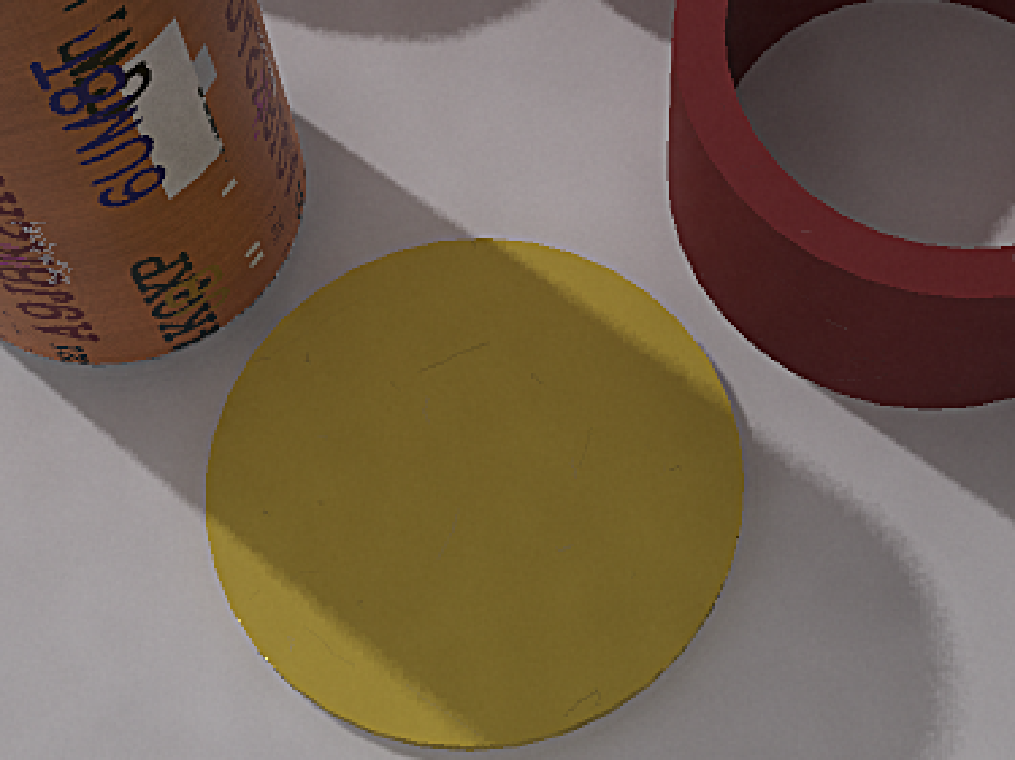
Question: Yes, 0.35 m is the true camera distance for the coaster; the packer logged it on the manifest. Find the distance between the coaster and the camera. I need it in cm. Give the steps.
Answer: Distance from the camera ≈ 35.0 cm (your figure)
Answer: 35.0 cm
